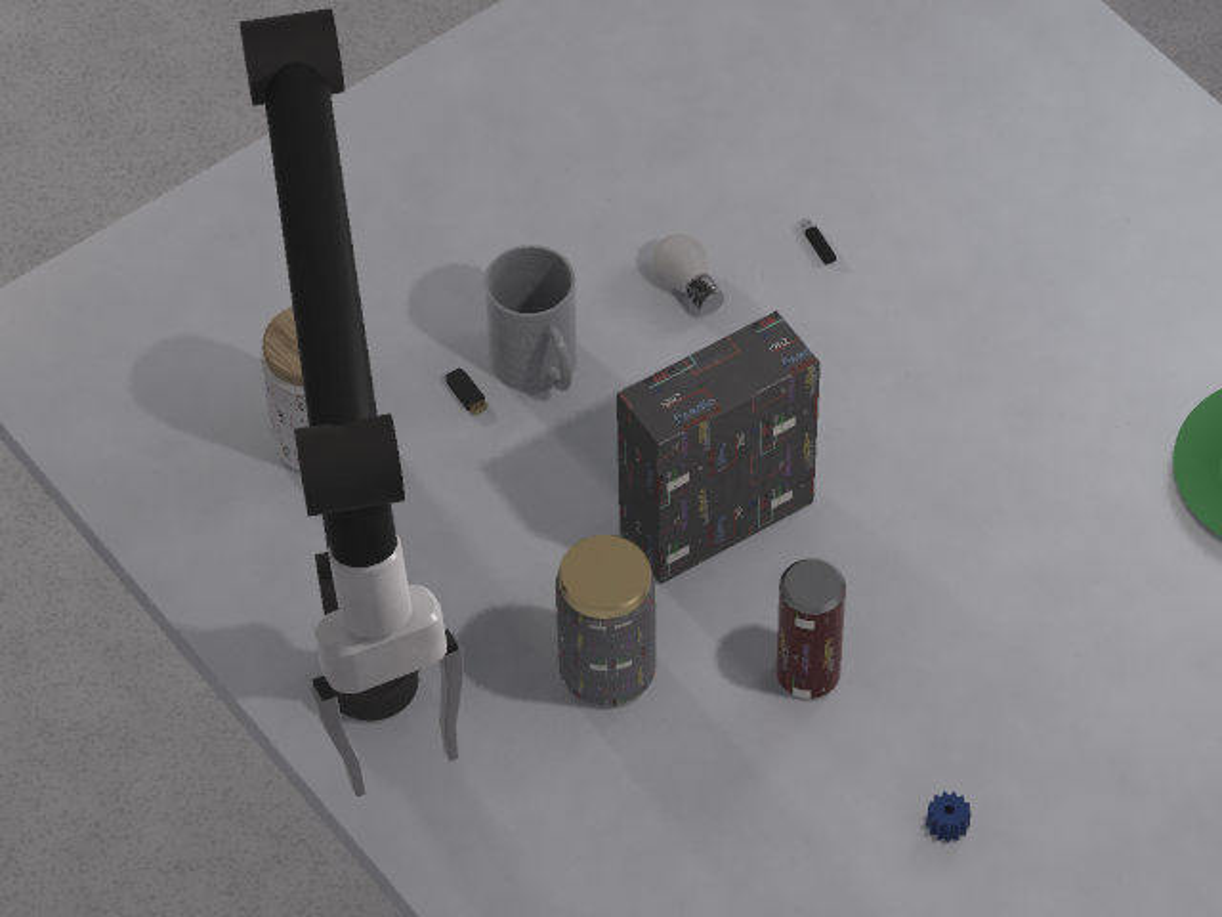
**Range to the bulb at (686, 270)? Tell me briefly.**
The depth of the bulb at (686, 270) is 3.38m.

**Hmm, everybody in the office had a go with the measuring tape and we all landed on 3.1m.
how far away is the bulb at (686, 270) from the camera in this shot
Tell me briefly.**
The distance between the lens and the bulb at (686, 270) is 3.1m.

